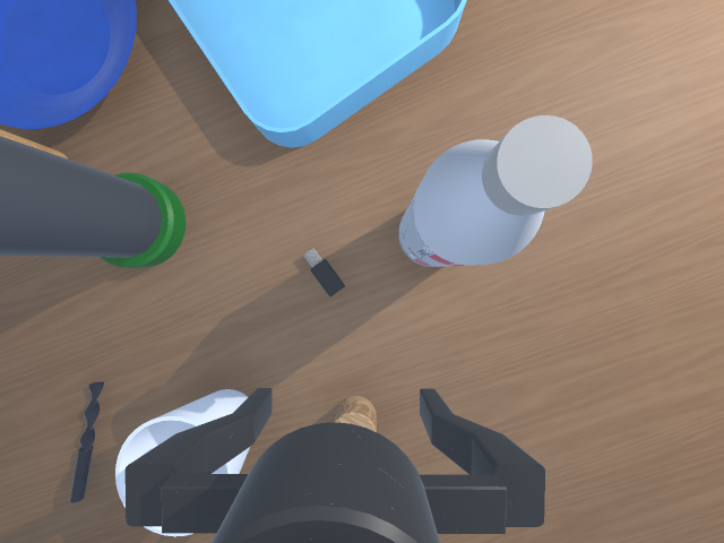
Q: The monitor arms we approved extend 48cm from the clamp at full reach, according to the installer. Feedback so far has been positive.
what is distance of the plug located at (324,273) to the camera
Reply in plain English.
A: The plug located at (324,273) is at a depth of 26.4cm.
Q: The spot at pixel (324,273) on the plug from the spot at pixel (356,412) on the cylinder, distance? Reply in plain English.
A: Measured point to point, the spot at pixel (324,273) on the plug and the spot at pixel (356,412) on the cylinder are 12.5cm apart.
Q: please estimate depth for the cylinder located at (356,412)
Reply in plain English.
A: The cylinder located at (356,412) is at a depth of 24.2cm.
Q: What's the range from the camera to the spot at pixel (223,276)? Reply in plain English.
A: The camera is separated from the spot at pixel (223,276) by 28cm.
